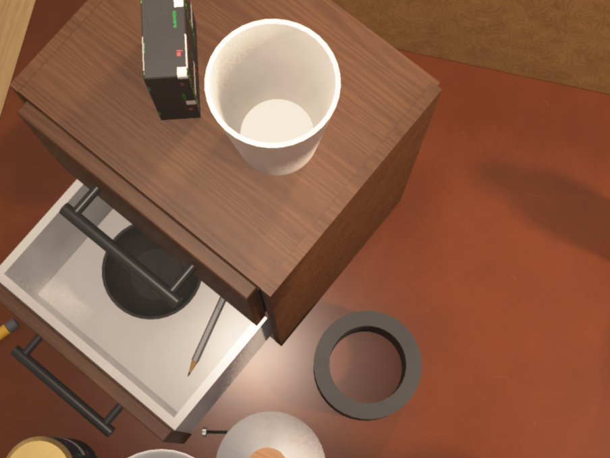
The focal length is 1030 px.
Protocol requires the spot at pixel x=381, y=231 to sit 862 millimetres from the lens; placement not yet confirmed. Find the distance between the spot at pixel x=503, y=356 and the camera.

approximately 1065 millimetres

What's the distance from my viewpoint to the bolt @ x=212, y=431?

approximately 1043 millimetres

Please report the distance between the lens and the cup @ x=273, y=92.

approximately 751 millimetres

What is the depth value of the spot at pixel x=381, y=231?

approximately 1094 millimetres

